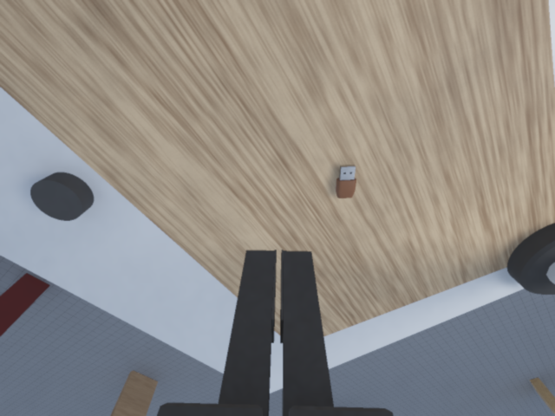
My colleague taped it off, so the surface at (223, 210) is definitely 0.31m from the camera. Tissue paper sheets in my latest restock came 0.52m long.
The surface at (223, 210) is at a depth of 0.31m.
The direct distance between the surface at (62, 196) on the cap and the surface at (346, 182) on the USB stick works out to 0.312m.
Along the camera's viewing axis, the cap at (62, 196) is 0.272m out.
